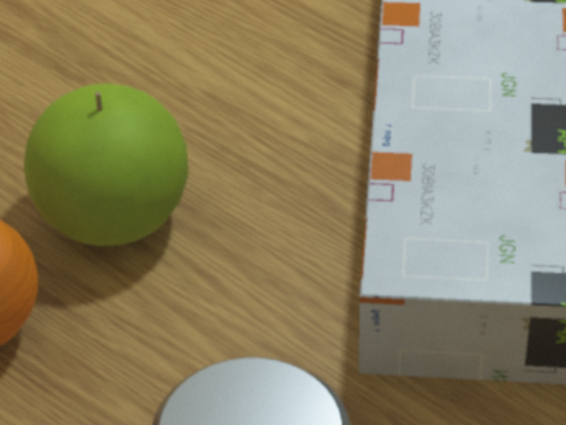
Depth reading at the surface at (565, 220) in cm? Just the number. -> 88.3
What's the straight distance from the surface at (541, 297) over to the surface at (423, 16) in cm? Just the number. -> 18.9
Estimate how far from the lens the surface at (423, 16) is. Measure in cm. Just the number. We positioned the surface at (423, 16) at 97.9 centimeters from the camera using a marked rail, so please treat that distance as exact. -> 97.9
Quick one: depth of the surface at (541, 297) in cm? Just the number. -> 85.2
